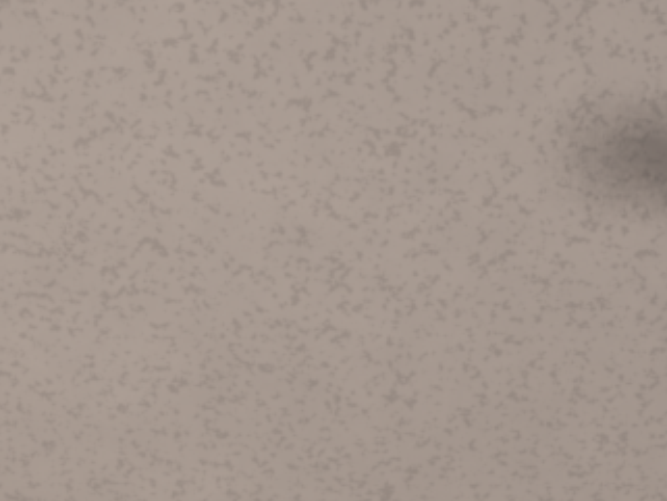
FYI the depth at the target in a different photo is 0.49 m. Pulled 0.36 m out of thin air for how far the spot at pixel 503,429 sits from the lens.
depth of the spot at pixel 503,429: 0.27 m
